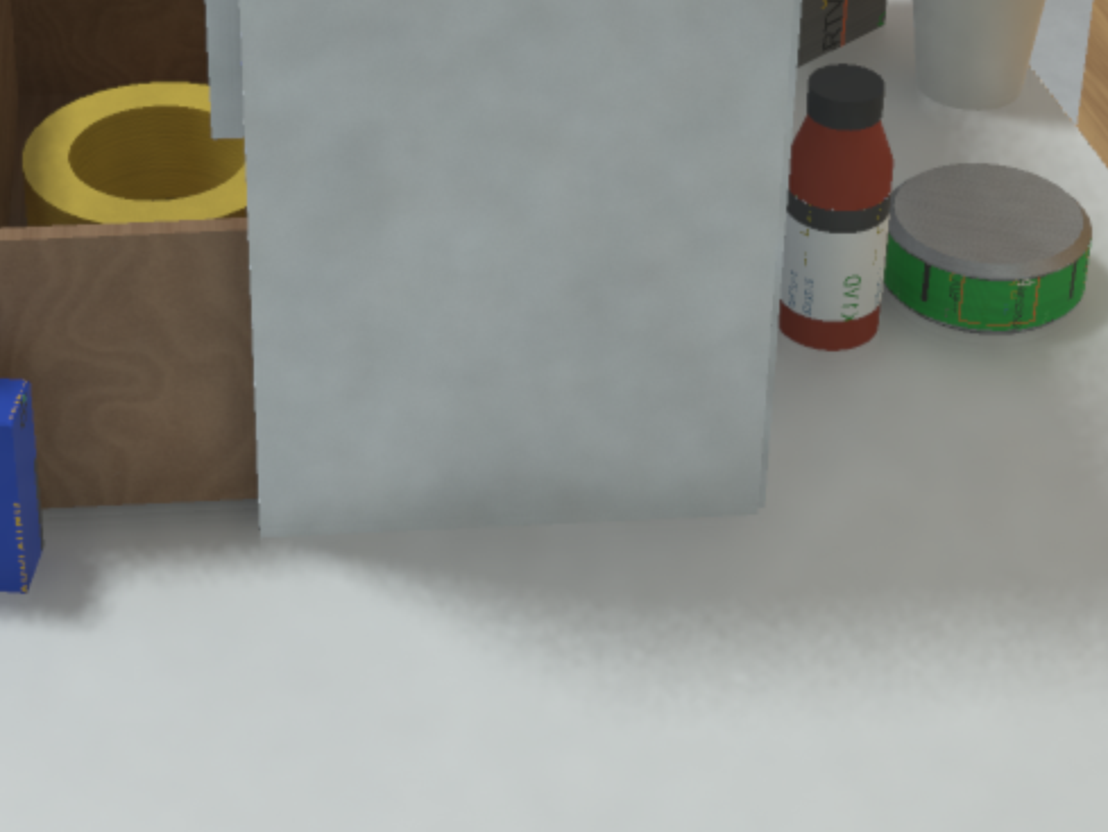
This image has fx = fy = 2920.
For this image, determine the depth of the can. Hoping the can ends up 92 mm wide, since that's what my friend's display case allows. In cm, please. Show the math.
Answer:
Actual size ≈ 8.1 cm
Endpoints: (888, 238), (1089, 260)
Size in the image = √((1089 - 888)² + (260 - 238)²) = 202 px
Distance = focal length · actual size / size in the image = 2920 · 8.1 / 202 = 117.1 cm
